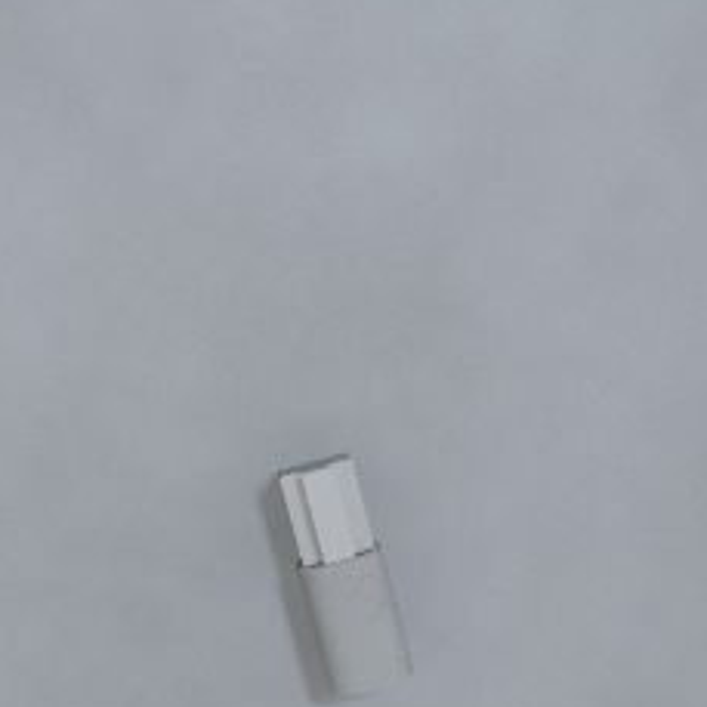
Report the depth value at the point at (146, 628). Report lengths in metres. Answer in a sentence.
I'd say 0.198 meters.
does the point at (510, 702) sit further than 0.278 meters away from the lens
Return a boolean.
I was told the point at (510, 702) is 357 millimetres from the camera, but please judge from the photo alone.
False
